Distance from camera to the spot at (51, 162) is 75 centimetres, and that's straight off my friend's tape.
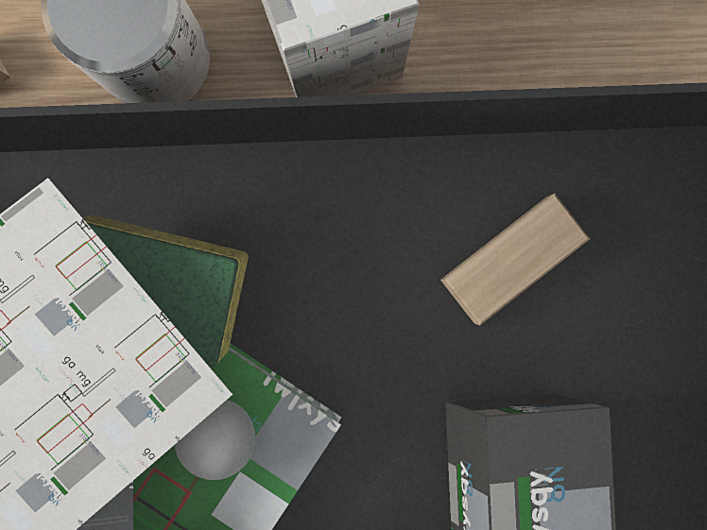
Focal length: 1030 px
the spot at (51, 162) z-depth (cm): 75
